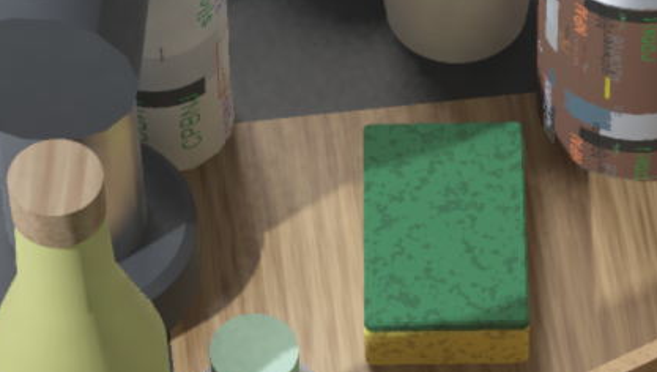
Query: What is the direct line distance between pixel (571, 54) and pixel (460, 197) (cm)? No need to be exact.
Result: 7 centimetres
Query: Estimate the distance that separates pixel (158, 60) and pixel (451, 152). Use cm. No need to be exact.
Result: 12 centimetres
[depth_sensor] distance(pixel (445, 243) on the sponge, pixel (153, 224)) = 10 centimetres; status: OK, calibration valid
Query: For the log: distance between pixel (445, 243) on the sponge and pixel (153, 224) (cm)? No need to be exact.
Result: 10 centimetres
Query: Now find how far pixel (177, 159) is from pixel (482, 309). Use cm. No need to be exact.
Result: 13 centimetres
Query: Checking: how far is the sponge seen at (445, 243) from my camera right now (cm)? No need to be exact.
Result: 150 centimetres
